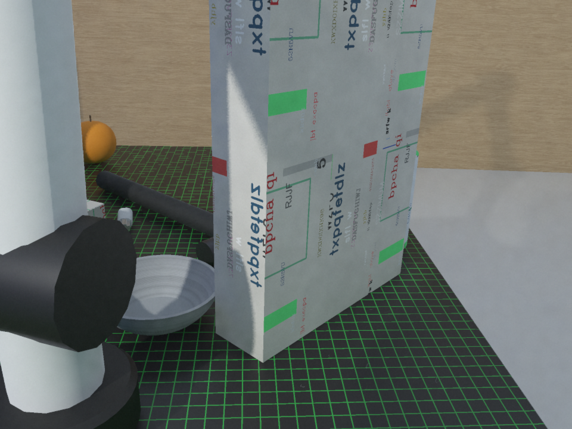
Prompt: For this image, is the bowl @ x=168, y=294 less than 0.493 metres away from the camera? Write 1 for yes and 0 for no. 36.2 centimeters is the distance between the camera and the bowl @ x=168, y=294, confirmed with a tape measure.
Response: 1

